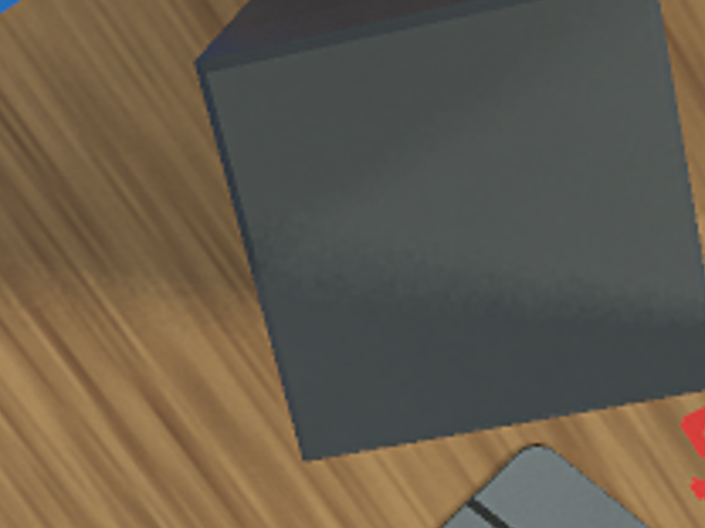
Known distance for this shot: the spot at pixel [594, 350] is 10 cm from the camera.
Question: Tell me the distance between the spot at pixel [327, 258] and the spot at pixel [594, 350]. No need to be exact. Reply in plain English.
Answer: In the real scene, the spot at pixel [327, 258] and the spot at pixel [594, 350] are separated by 2 cm, point to point.

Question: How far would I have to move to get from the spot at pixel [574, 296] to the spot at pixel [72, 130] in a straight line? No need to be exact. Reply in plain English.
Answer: The distance from the spot at pixel [574, 296] to the spot at pixel [72, 130] is 6 cm.

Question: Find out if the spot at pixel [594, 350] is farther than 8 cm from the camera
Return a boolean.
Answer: true

